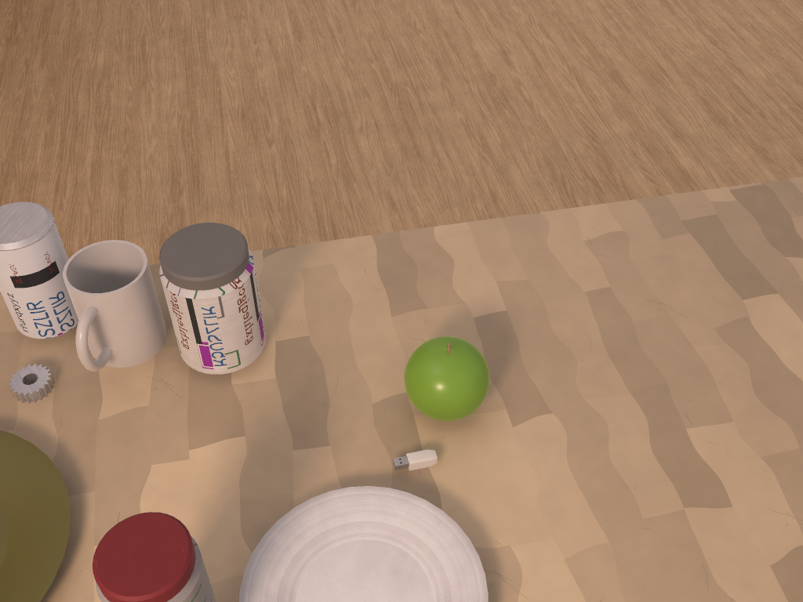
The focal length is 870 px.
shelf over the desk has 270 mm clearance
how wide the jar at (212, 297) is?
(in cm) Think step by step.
Depth: about 75.6 cm
Edges: (168, 310), (257, 286)
Apparent size = sqrt((257 - 168)^2 + (310 - 286)^2) = 92 px
Real size = depth * apparent size / focal length = 75.6 * 92 / 870 = 8.0 cm
